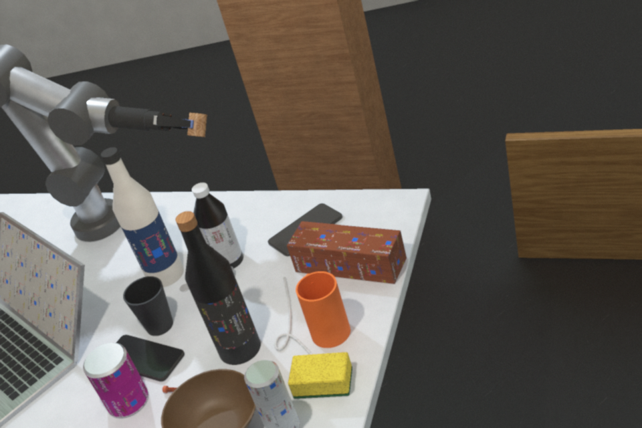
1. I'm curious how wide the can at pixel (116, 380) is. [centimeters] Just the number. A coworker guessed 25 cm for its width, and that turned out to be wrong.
7
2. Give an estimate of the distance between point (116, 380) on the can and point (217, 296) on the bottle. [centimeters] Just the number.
21
